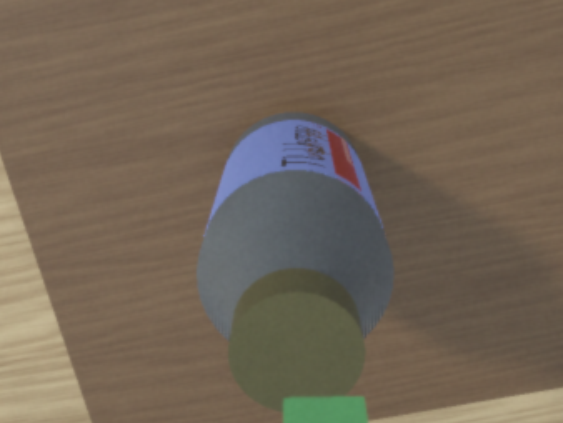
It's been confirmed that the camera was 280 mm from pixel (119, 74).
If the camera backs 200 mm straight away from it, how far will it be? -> 480 mm
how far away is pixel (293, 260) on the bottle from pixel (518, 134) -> about 146 mm
